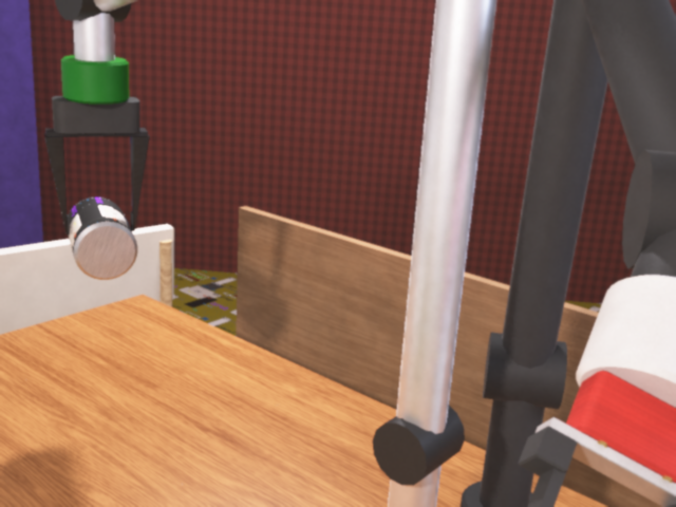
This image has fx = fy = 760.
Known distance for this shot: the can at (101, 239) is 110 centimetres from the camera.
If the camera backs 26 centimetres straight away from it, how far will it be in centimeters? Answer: 136 centimetres.
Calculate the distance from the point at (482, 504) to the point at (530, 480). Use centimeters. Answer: Roughly 7.7 centimetres.
